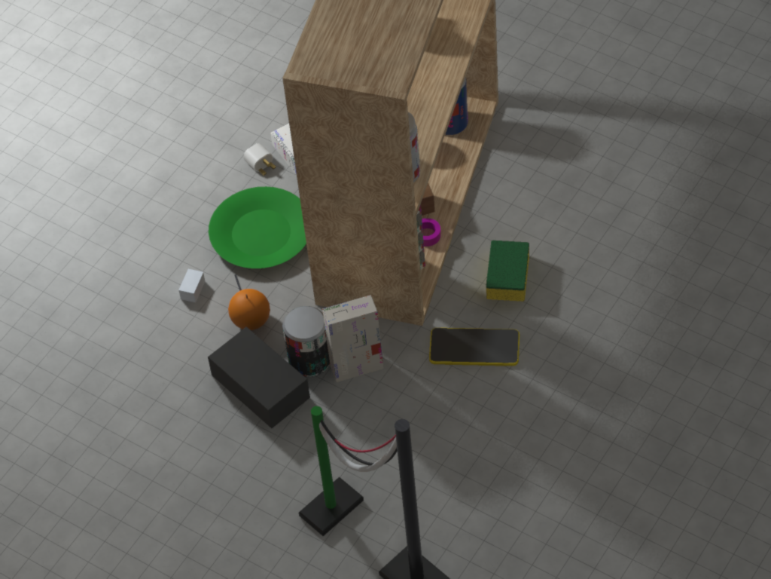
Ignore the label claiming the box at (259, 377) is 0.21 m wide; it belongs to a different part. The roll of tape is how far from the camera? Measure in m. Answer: 3.88 m
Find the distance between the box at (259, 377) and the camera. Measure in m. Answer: 3.67 m
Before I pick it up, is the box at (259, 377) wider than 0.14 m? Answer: no
